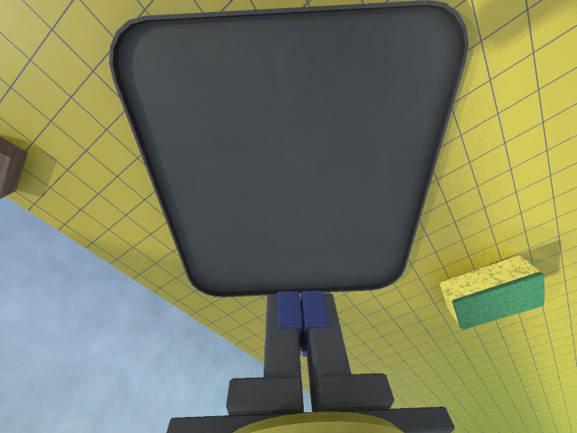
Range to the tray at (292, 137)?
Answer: ~22.7 cm
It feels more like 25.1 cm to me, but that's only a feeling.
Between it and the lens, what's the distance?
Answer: ~22.7 cm
